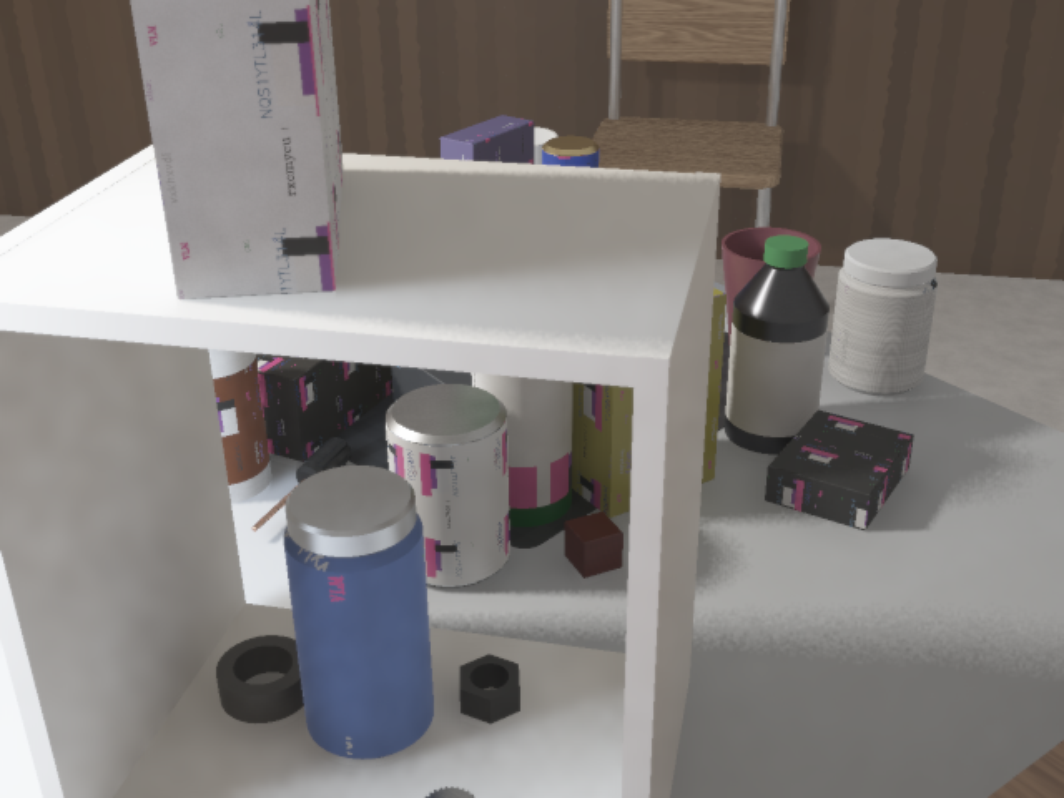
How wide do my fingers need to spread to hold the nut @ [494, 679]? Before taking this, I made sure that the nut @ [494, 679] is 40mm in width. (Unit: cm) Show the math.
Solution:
True span ~ 4.0 cm (given)
Answer: 4.0 cm
